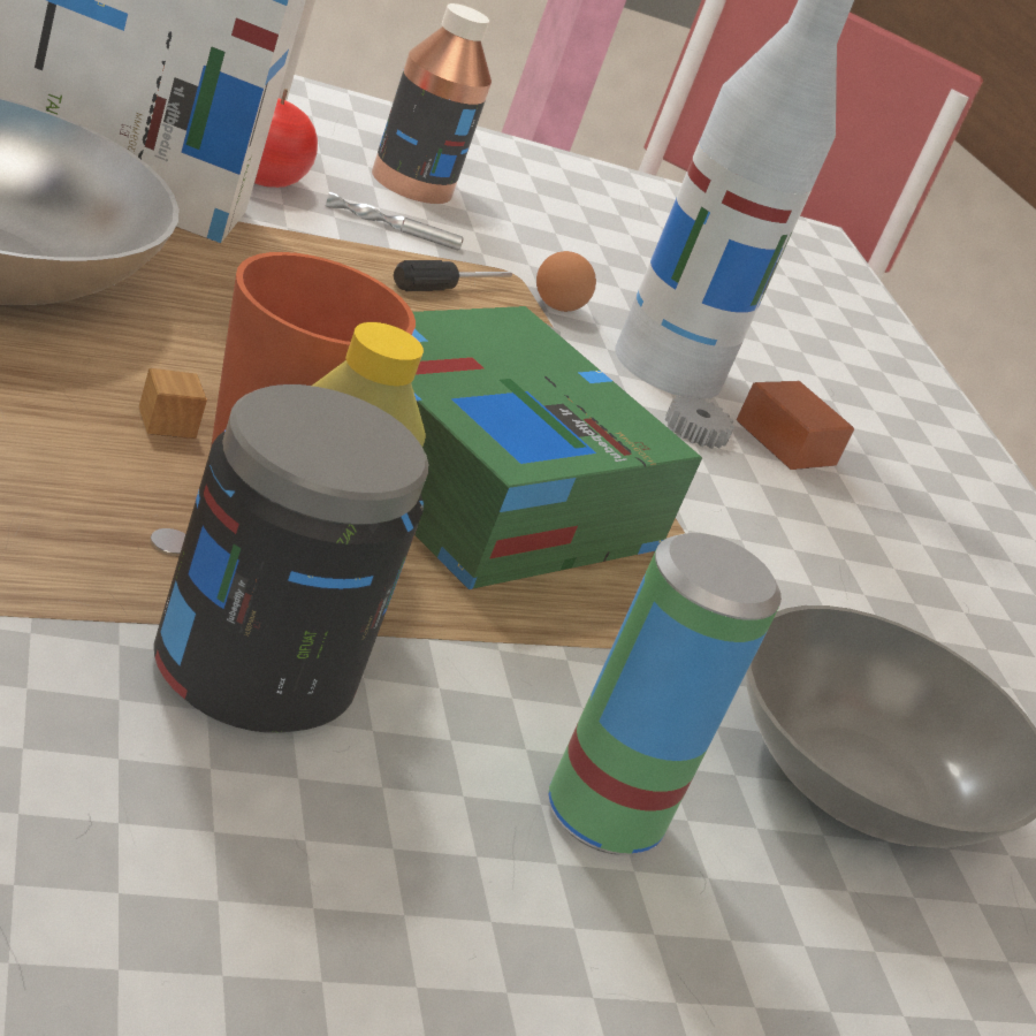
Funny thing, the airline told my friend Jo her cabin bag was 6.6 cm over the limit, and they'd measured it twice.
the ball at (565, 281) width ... 3.8 cm.
